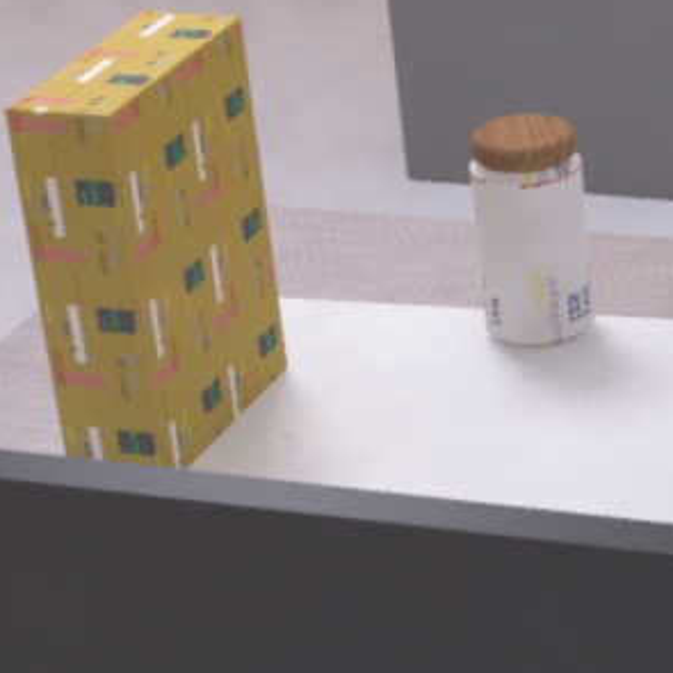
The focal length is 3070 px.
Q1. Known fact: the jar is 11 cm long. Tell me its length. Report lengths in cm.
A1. 11 cm

